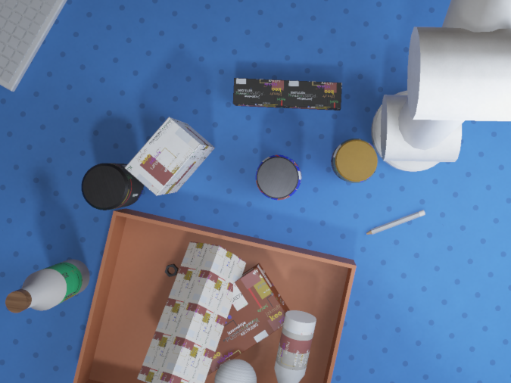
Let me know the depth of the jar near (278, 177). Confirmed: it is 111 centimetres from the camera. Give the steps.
Depth ≈ 111.0 cm (your figure)
No estimate is needed, so the answer is 111.0 cm.
